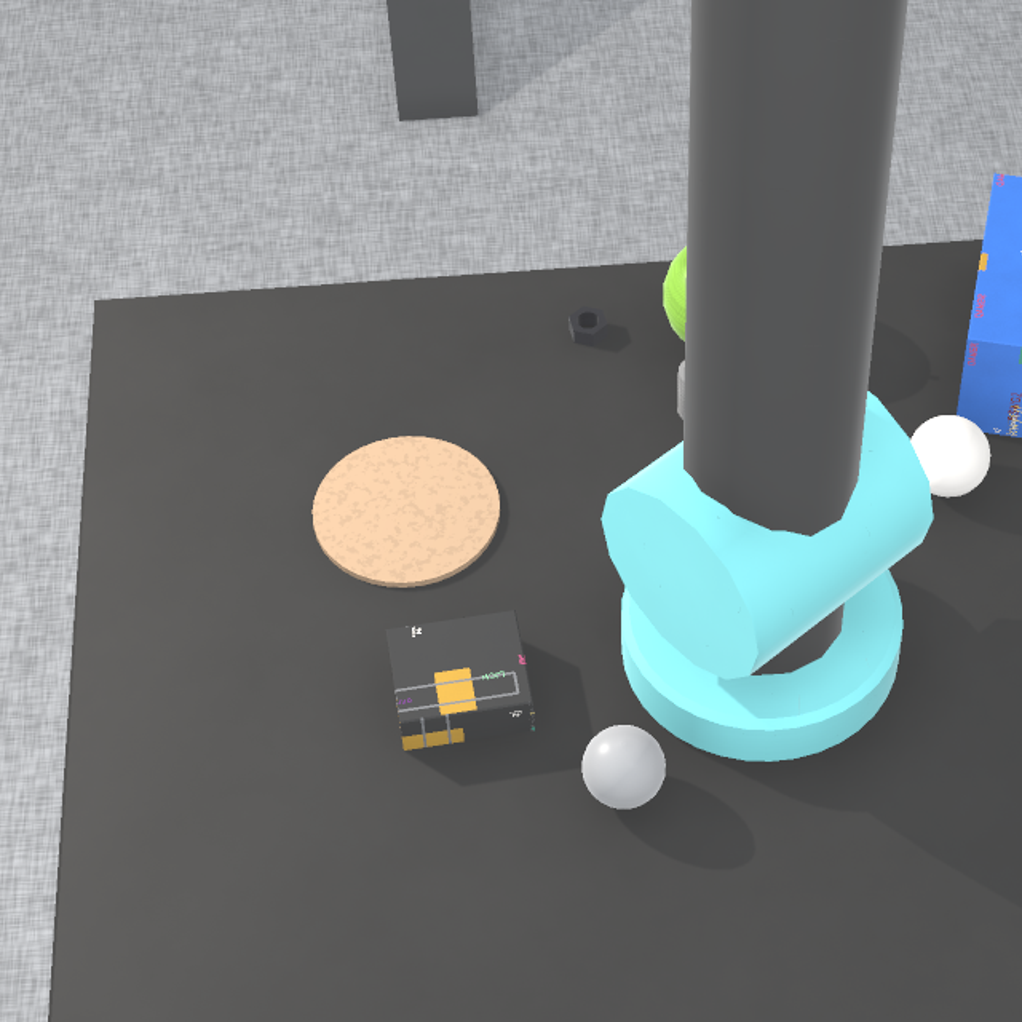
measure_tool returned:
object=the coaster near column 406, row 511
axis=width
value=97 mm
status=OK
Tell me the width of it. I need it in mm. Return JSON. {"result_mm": 97}
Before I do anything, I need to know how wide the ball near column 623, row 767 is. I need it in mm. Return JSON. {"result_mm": 38}
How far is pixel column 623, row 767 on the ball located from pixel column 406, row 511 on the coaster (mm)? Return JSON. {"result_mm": 215}
